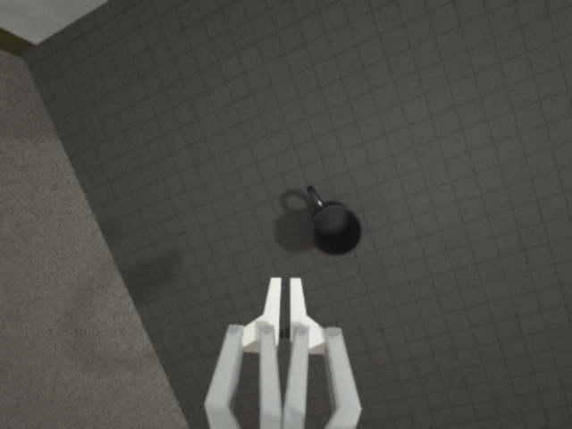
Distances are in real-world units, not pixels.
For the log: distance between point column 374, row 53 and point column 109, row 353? approximately 2.093 m
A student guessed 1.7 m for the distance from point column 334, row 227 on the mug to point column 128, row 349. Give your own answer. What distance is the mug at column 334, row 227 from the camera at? approximately 0.377 m
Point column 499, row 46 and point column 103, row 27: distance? approximately 0.621 m
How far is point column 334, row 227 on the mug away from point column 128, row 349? approximately 1.78 m
